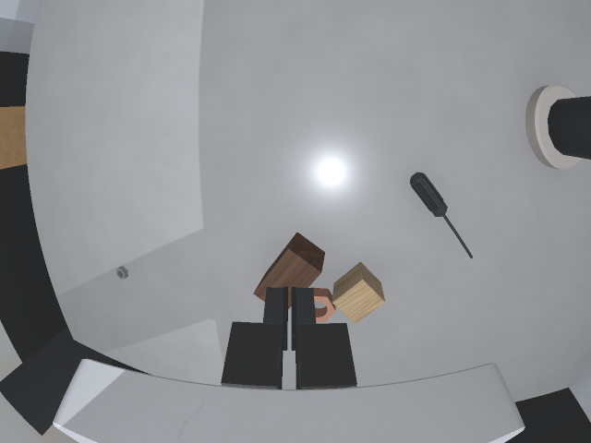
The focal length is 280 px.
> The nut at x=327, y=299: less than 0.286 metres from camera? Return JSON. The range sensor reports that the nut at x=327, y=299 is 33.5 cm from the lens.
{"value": false}
